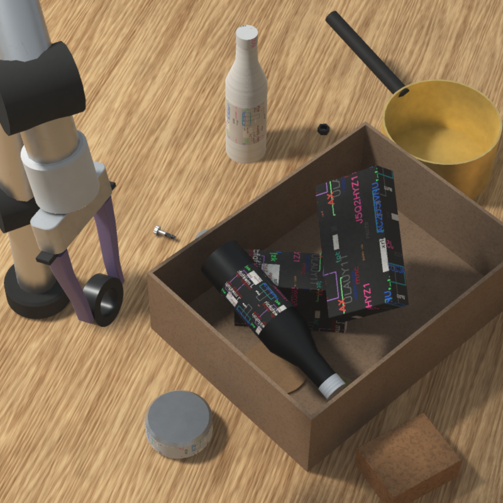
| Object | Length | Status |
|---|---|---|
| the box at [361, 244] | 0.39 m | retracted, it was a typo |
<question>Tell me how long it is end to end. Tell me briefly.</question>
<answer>Looks like 0.18 m.</answer>
